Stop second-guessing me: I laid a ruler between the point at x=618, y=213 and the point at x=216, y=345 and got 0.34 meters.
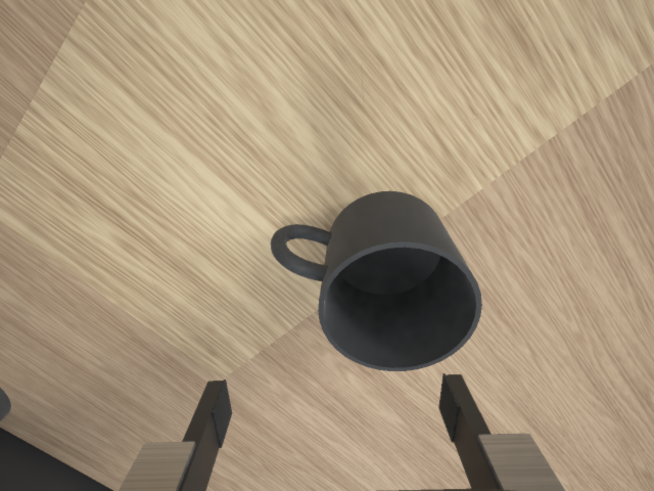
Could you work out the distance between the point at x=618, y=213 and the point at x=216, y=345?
0.34 meters

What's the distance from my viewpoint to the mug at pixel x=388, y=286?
about 0.27 meters

